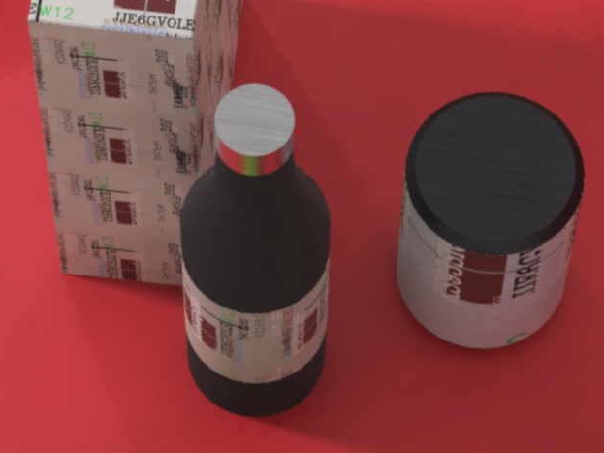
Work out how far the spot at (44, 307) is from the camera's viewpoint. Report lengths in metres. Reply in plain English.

It's roughly 1.53 m from the lens.

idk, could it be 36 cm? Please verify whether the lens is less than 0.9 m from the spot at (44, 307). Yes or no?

no

